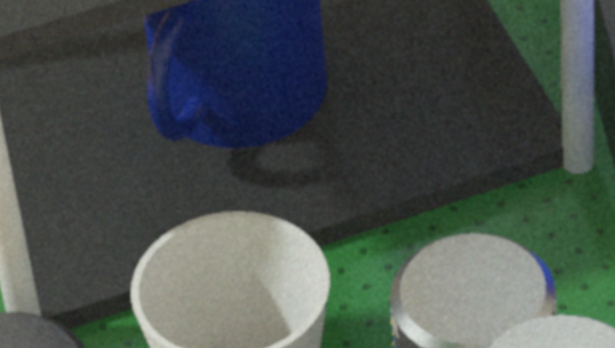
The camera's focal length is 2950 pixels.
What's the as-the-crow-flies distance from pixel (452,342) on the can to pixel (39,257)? 266 millimetres
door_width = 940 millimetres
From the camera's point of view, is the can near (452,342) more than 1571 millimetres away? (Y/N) N
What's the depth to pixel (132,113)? 1409 millimetres
